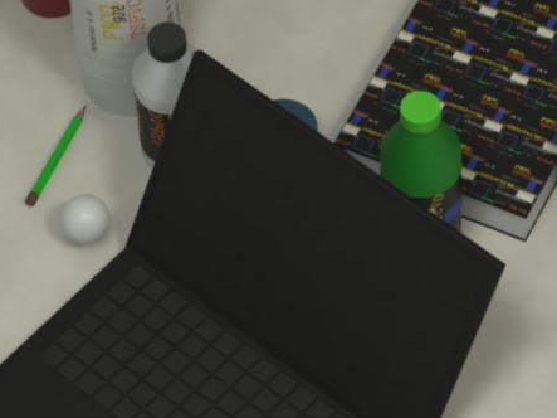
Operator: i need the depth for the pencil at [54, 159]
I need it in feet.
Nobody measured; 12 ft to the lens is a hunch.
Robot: 9.3 ft
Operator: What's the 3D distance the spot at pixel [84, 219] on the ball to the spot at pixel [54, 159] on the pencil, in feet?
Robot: 0.3 ft
